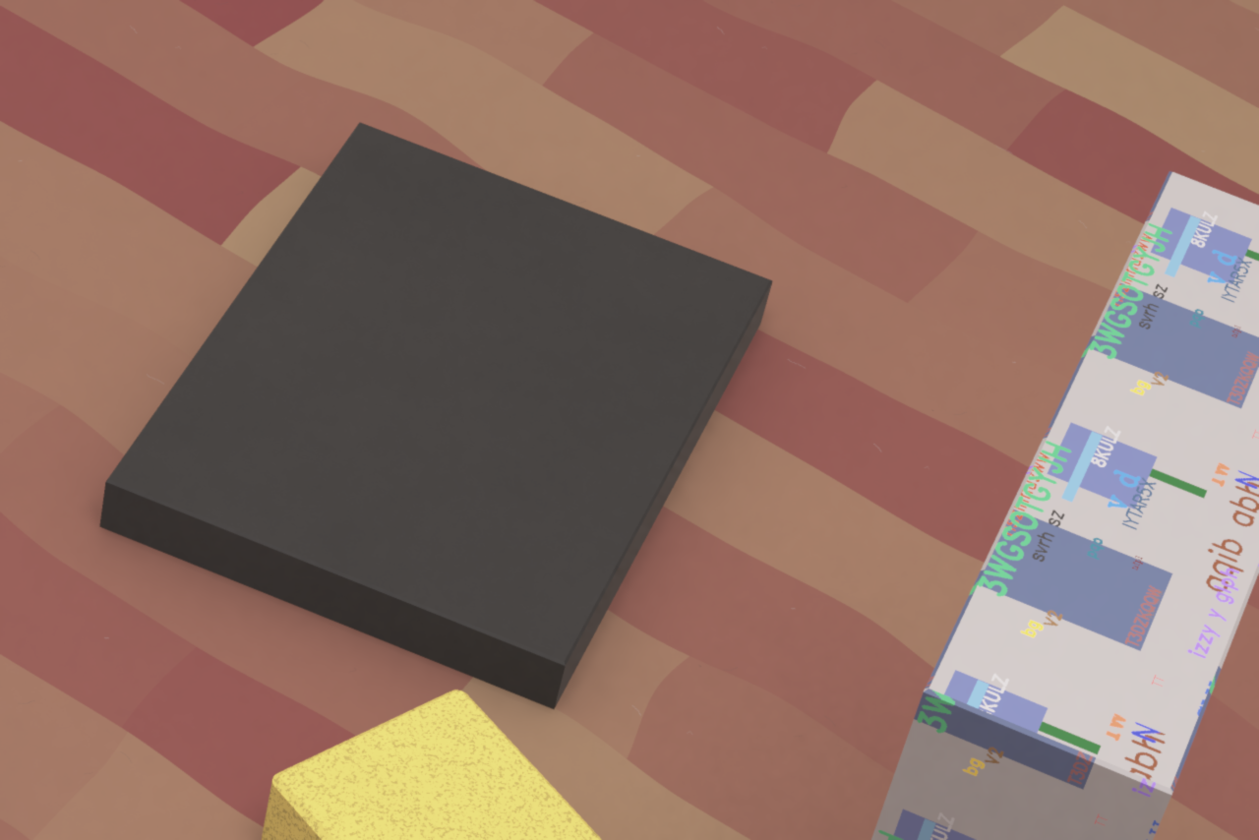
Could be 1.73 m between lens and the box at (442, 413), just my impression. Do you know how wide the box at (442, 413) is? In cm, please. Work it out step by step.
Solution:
Depth ≈ 124.6 cm
Opposite edges: (222, 318), (667, 496)
Size in the image = √((667 - 222)² + (496 - 318)²) = 479 px
Focal length ≈ 3960 px
True size = depth · size in the image / focal length = 124.6 · 479 / 3960 = 15.1 cm
